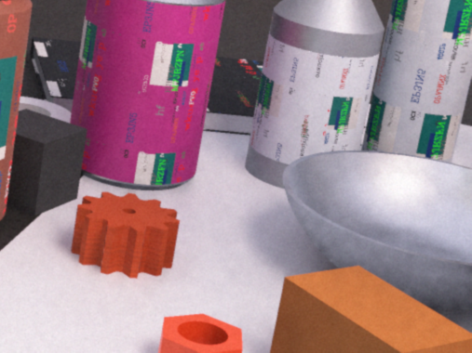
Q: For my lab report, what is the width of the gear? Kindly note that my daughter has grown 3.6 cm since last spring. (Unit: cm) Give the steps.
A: Distance from the camera: about 65.5 cm
Edges: (75, 226), (175, 242)
Apparent span = sqrt((175 - 75)^2 + (242 - 226)^2) = 101 px
Focal length: about 1390 px
Actual span = distance from the camera * apparent span / focal length = 65.5 * 101 / 1390 = 4.8 cm
